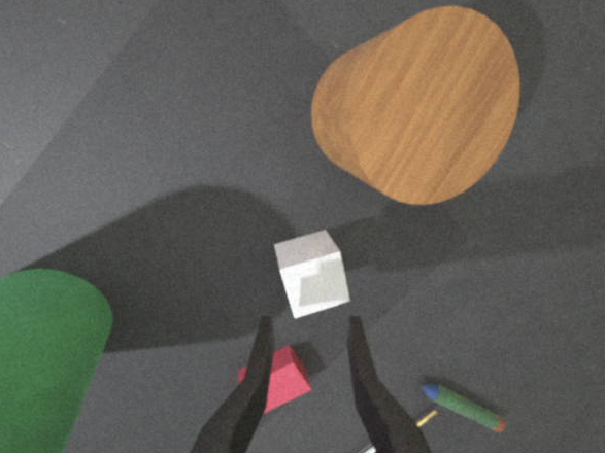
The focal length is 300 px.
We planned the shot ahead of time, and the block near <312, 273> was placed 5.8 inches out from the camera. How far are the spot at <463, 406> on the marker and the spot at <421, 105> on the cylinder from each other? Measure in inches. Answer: 10.1
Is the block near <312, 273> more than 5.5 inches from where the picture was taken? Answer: Yes.
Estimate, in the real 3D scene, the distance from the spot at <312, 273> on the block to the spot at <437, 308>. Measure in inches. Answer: 4.7
